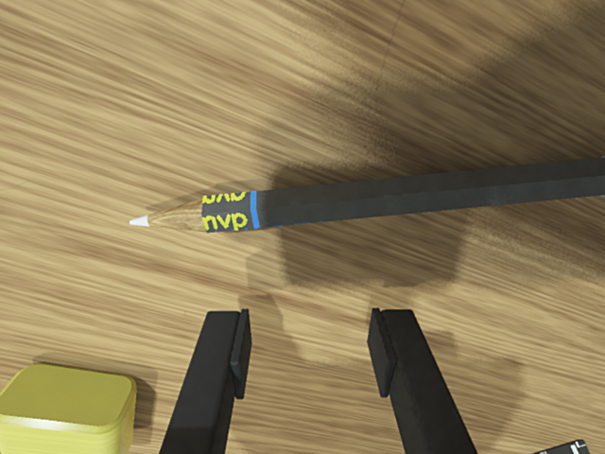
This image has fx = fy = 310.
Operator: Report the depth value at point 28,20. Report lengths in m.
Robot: 0.064 m
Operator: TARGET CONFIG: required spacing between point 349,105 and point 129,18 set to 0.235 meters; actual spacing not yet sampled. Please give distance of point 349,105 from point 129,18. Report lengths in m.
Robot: 0.05 m
